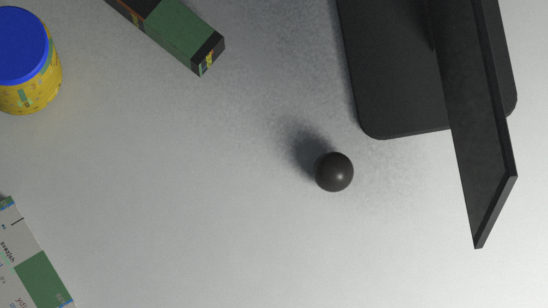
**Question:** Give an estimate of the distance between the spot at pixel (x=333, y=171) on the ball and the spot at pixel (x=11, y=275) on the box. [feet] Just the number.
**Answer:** 1.1

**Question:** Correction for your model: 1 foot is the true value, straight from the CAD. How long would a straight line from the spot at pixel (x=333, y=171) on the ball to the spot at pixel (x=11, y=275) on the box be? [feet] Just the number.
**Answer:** 1

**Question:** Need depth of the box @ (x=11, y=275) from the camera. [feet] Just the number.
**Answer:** 6.4

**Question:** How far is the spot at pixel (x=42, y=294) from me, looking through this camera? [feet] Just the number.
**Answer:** 6.3

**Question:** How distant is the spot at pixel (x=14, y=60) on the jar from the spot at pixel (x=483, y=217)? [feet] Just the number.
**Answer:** 1.4

